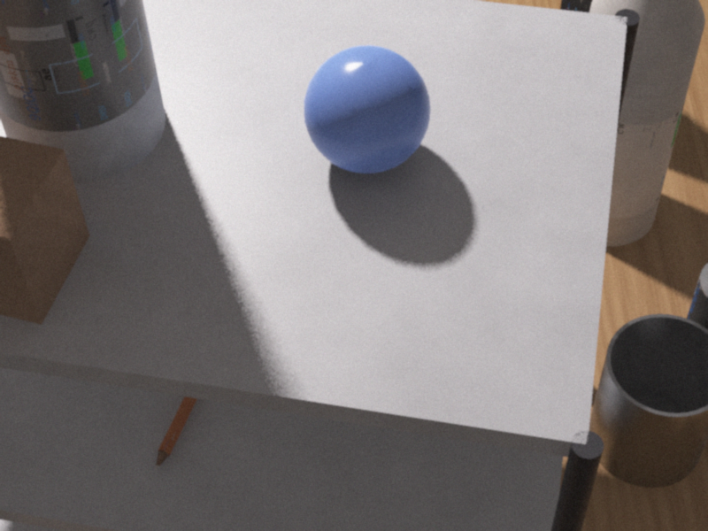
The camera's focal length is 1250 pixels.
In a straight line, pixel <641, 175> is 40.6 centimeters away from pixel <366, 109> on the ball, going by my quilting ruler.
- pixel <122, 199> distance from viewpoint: 55.4 centimeters
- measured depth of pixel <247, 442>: 65.2 centimeters
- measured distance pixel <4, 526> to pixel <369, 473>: 28.2 centimeters
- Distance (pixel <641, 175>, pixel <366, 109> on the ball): 40.6 centimeters
